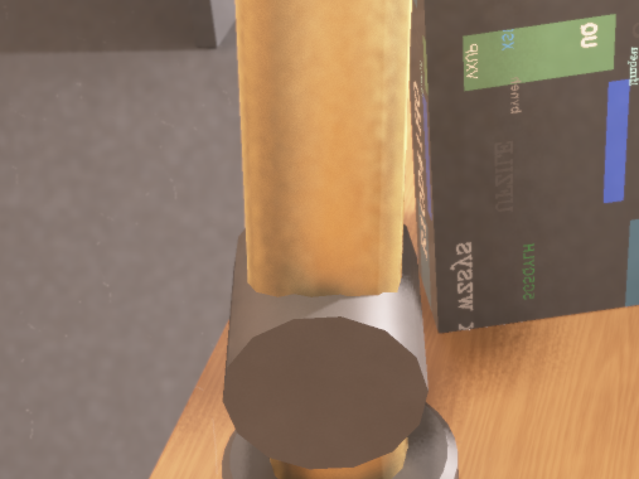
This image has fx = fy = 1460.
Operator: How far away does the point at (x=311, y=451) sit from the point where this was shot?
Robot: 553 millimetres
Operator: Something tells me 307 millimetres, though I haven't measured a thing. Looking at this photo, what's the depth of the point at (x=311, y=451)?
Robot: 553 millimetres
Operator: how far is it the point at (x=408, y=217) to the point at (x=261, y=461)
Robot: 235 millimetres
